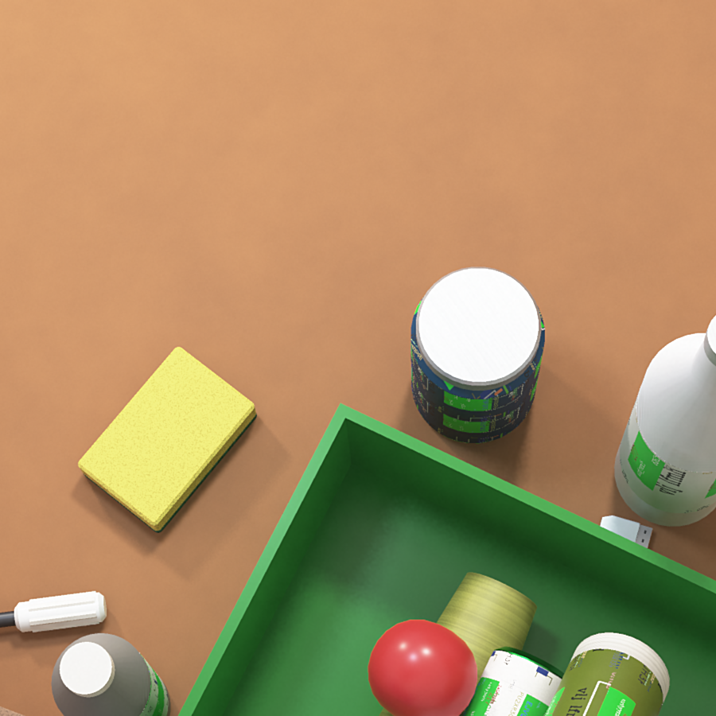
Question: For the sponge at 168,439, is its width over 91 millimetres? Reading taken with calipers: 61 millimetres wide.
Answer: No.

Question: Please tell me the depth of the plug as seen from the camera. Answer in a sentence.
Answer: That's 1165 millimetres.

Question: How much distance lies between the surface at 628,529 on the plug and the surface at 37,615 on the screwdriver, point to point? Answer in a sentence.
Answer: I get 333 millimetres.

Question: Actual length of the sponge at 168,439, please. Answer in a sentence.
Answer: It's 91 millimetres long.

